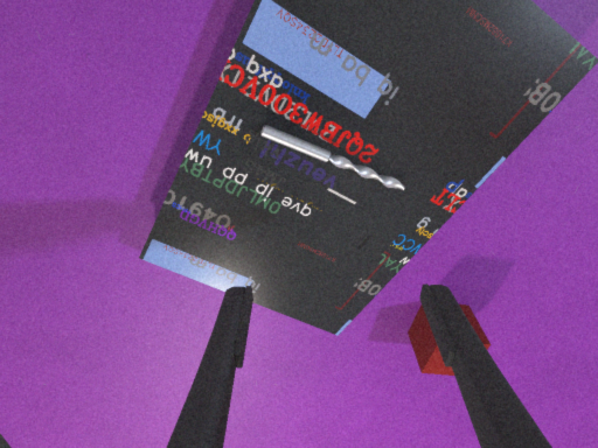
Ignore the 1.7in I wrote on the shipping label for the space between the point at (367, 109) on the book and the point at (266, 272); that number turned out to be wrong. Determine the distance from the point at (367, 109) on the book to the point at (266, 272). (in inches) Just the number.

3.8

